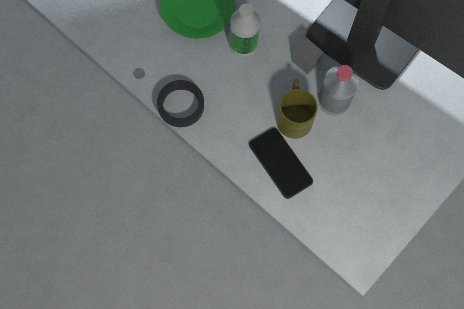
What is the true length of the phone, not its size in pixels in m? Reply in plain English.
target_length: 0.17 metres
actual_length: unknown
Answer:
The true length of the phone, not its pixel size, is 0.15 metres.
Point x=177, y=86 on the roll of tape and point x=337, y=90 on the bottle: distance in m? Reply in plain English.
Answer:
A string stretched from point x=177, y=86 on the roll of tape to point x=337, y=90 on the bottle would measure 0.34 metres.
